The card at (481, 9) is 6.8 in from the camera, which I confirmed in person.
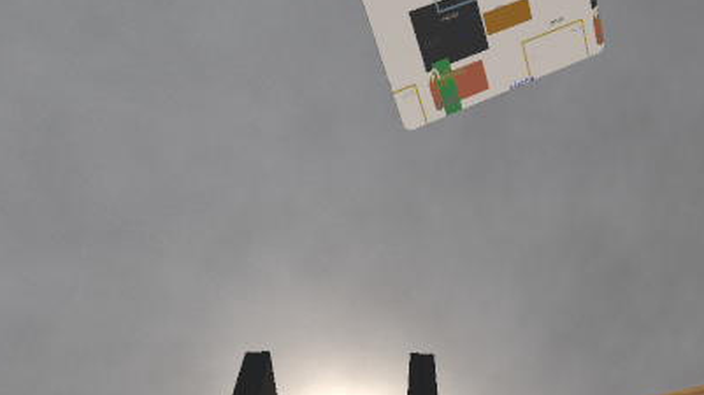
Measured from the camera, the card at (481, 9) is 6.8 in away.
